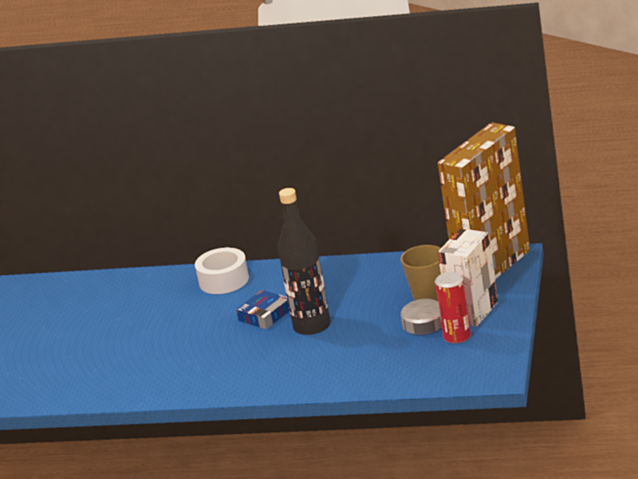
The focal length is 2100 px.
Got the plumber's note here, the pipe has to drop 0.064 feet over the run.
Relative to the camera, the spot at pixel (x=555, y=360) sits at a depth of 16 feet.
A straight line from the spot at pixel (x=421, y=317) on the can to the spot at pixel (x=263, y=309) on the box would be 1.1 feet long.
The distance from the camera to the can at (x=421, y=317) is 13.3 feet.
